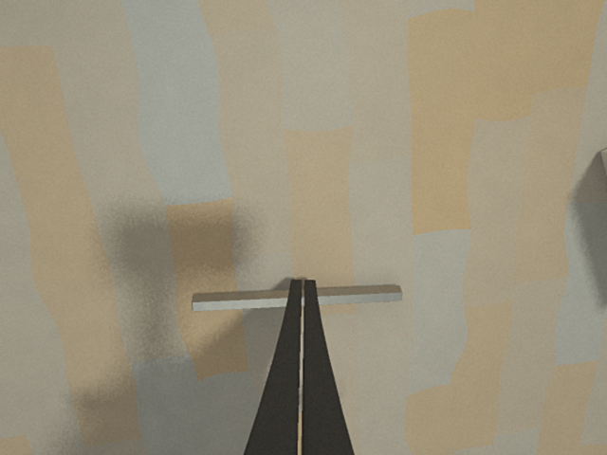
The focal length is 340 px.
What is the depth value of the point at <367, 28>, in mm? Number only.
116
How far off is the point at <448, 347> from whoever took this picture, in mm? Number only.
153
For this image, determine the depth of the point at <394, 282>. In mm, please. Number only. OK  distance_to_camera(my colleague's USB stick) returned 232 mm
142
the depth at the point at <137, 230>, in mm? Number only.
125
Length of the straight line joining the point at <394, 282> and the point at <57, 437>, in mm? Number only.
157
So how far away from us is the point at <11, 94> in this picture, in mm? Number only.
110
